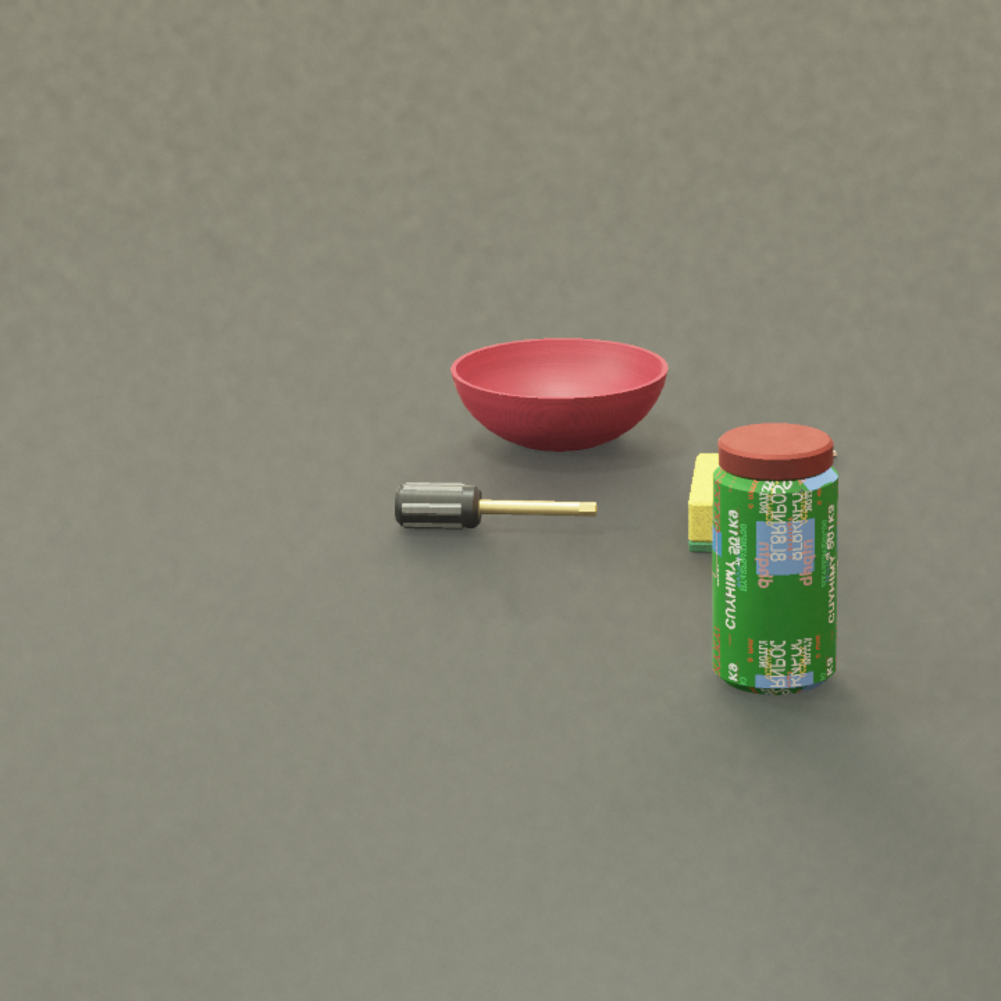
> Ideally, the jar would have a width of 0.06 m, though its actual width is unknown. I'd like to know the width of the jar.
0.07 m
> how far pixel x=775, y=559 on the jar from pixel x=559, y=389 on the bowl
0.55 m
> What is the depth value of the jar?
2.35 m
